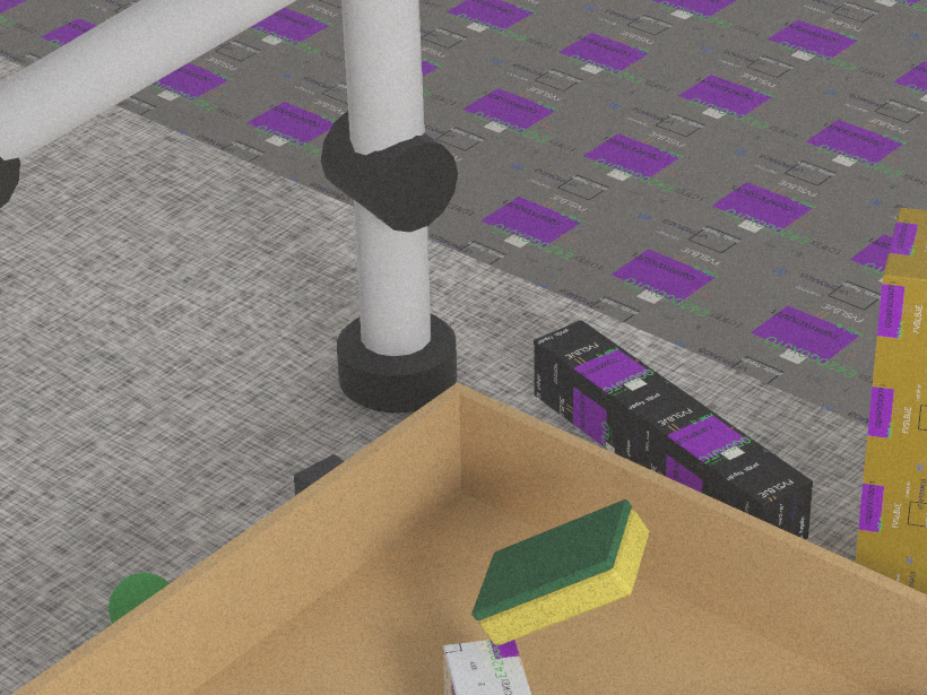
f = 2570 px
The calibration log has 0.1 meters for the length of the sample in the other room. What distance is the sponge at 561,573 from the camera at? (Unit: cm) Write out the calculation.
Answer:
Real span ≈ 9.7 cm
Edges: (474, 608), (645, 540)
Span in pixels = √((645 - 474)² + (608 - 540)²) = 184 px
Depth = focal length × real span / span in pixels = 2570 × 9.7 / 184 = 135.5 cm
